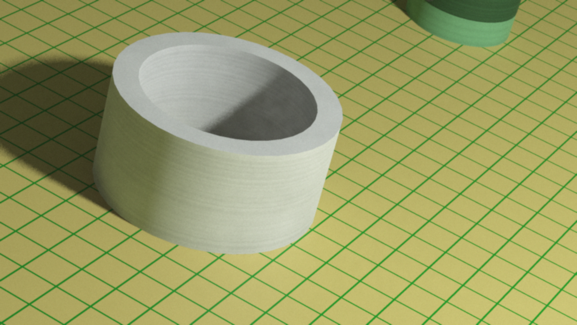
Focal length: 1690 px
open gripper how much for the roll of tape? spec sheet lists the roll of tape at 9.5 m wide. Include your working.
9.5 m can't be right, so I'll go by the picture.
Distance from the camera ≈ 69.4 cm
Edge pixels: (104, 111), (326, 175)
Span in the image = √((326 - 104)² + (175 - 111)²) = 231 px
Physical span = distance from the camera · span in the image / focal length = 69.4 · 231 / 1690 = 9.5 cm
